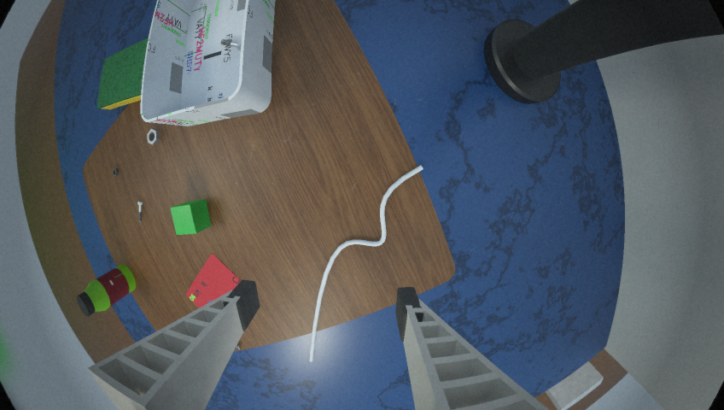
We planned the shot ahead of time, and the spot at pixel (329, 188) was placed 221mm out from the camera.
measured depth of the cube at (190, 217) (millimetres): 197
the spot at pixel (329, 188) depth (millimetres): 221
